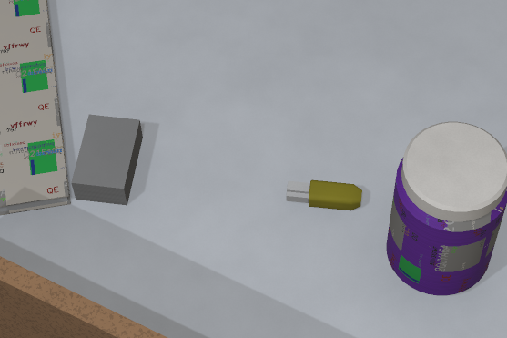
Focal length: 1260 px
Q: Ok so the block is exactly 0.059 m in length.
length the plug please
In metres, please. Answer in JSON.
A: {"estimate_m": 0.048}
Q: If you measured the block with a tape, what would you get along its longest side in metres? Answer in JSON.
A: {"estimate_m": 0.059}
